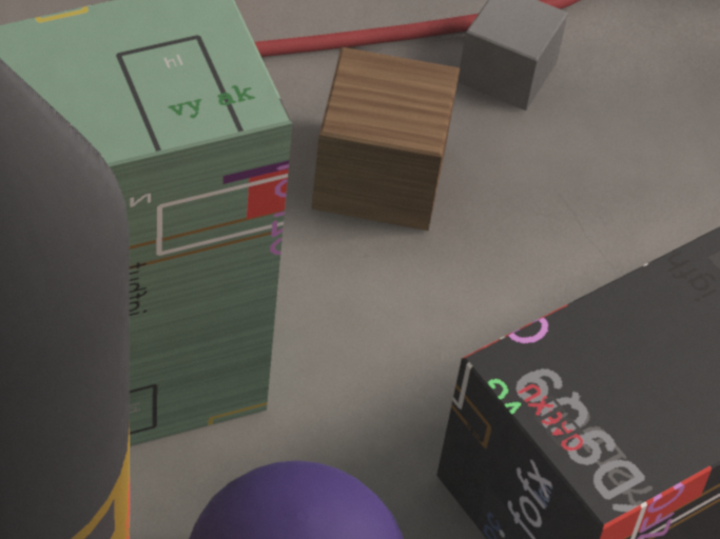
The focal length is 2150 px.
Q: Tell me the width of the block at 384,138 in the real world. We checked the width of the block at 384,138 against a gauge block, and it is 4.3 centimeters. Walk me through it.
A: Real span = 4.3 cm (your figure)
There's nothing to calculate: the width is 4.3 cm.
